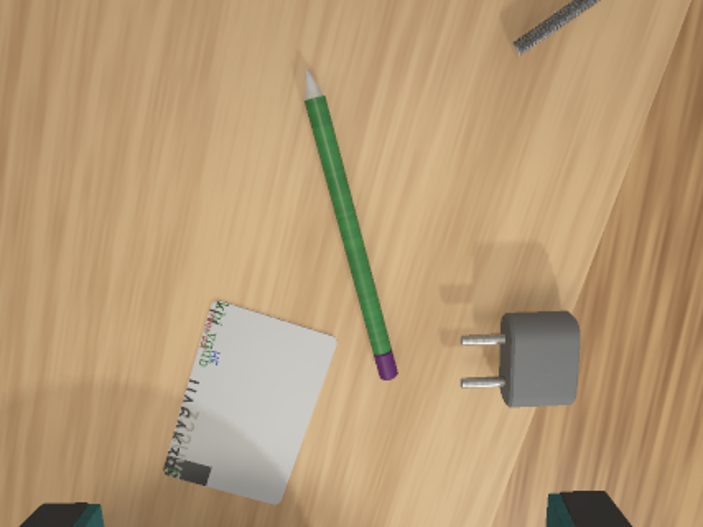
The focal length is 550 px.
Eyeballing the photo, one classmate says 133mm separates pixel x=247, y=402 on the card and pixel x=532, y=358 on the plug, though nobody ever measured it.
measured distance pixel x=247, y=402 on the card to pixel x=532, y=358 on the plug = 121mm.
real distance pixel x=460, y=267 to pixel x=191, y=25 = 137mm.
